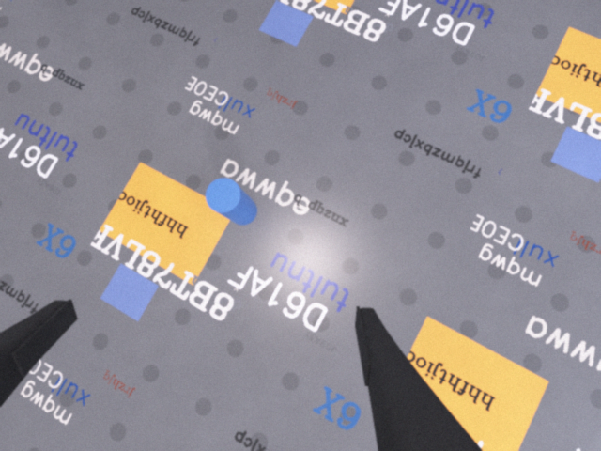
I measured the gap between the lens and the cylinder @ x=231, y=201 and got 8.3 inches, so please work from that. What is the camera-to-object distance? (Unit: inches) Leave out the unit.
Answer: 8.3
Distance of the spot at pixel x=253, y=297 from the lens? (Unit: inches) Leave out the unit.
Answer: 9.9
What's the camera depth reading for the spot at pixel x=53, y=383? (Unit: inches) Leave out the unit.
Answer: 10
